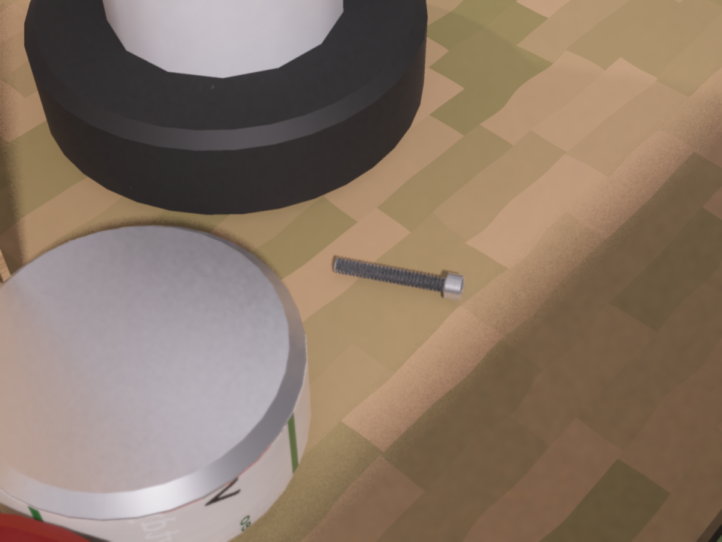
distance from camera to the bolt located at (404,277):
31 cm
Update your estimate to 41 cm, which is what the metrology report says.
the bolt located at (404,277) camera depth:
41 cm
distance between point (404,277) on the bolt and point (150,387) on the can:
11.7 cm
